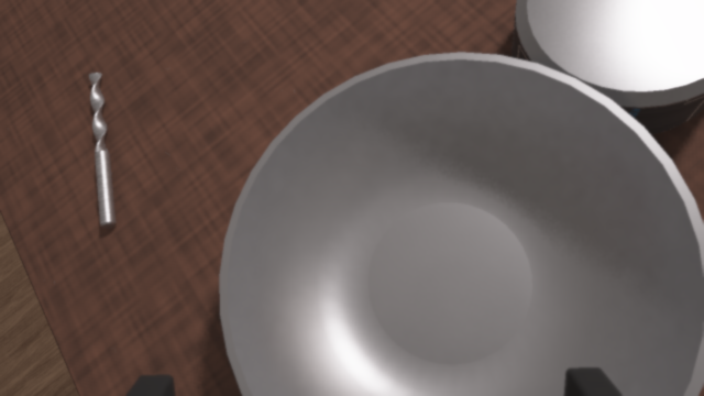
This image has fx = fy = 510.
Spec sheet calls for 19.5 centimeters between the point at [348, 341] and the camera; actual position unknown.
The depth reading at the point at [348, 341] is 20.2 centimeters.
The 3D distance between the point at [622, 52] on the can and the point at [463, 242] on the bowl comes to 9 centimeters.
